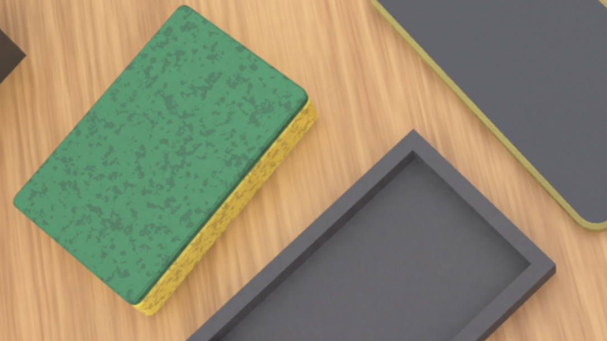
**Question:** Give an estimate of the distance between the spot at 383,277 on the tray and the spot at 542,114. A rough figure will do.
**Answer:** 0.09 metres

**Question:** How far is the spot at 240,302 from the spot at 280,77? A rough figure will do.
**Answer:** 0.09 metres

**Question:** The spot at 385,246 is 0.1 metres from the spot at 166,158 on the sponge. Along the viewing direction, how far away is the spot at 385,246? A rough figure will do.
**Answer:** 0.53 metres

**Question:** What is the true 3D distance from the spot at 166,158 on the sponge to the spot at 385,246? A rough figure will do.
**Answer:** 0.1 metres

